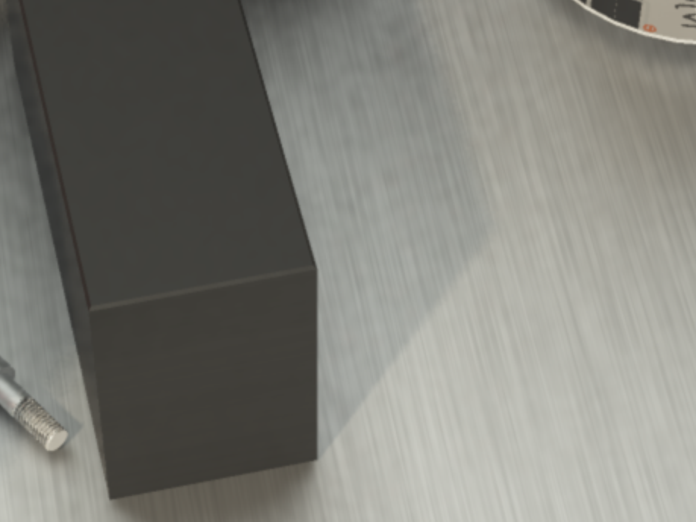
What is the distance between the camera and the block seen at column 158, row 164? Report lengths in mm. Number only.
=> 471
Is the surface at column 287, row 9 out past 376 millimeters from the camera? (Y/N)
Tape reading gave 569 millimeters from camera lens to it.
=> Y
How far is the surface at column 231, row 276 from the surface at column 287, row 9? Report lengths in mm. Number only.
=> 123
